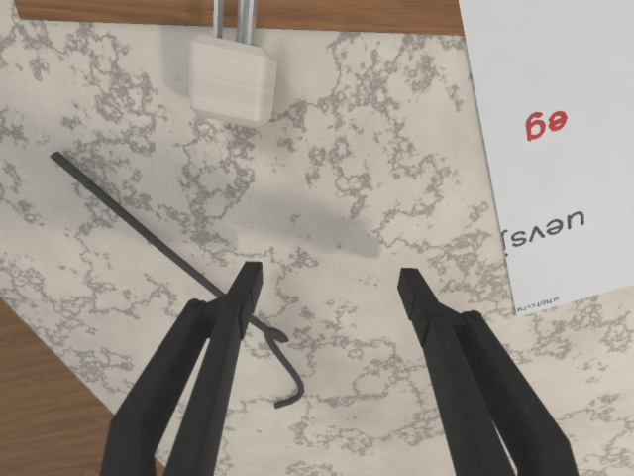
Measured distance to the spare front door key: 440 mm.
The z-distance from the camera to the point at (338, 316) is 201 mm.
